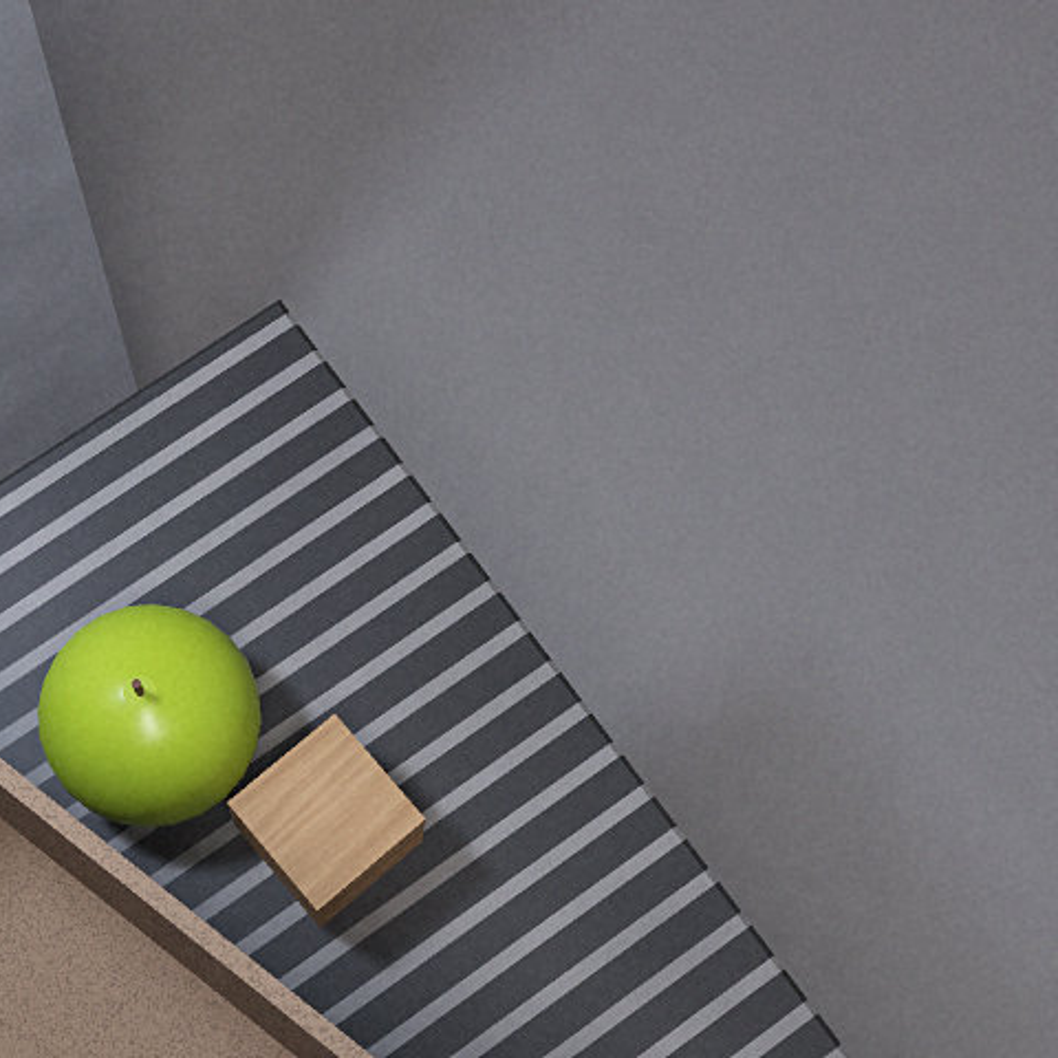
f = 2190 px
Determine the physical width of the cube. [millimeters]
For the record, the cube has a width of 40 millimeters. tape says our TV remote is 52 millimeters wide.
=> 40
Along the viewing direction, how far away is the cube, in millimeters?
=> 587
